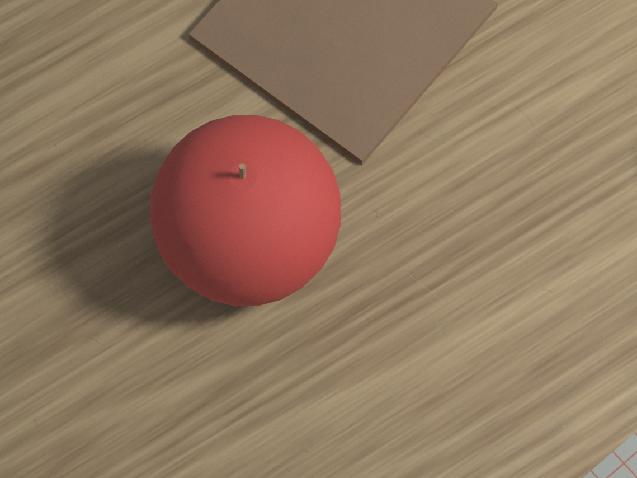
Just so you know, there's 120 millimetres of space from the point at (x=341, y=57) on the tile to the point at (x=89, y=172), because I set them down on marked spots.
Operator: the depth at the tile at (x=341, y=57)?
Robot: 982 millimetres
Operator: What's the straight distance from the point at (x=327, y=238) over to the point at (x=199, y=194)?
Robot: 56 millimetres
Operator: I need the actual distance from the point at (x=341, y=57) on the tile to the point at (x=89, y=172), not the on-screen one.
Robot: 120 millimetres
